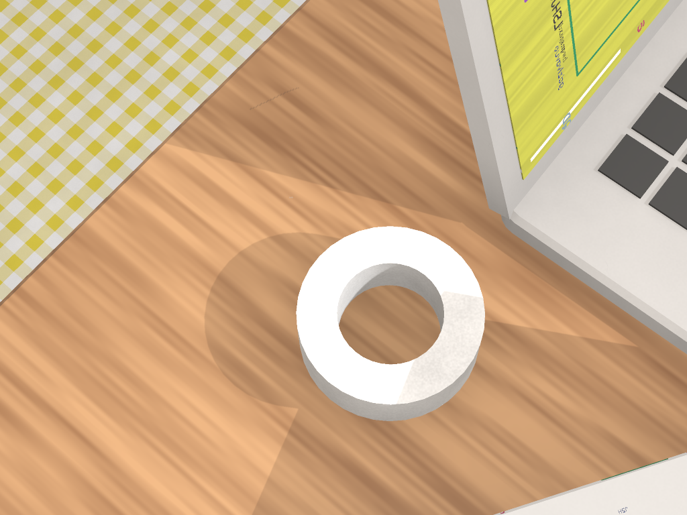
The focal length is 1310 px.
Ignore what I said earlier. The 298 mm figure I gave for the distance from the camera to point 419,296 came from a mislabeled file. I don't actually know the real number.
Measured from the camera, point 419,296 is 411 mm away.
